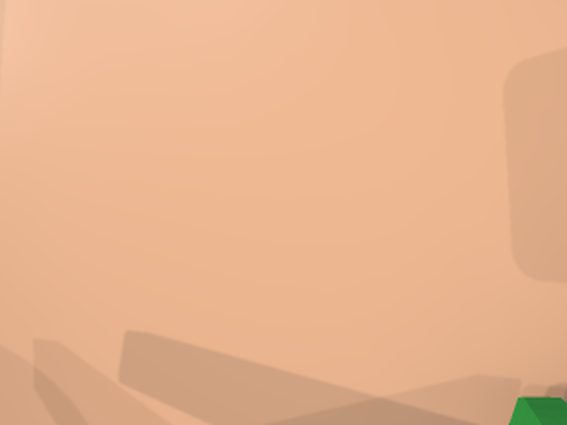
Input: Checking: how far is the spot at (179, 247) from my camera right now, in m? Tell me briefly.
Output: Roughly 0.123 m.
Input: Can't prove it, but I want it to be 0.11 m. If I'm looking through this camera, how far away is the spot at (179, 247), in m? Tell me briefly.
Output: Looks like 0.123 m.
